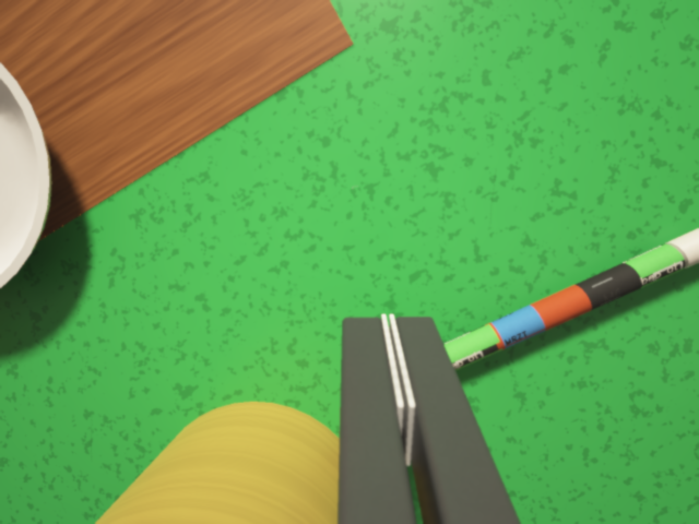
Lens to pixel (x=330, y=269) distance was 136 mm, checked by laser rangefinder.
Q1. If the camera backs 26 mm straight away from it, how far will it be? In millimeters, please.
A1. 162

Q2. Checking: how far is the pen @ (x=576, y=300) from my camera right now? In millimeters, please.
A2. 122

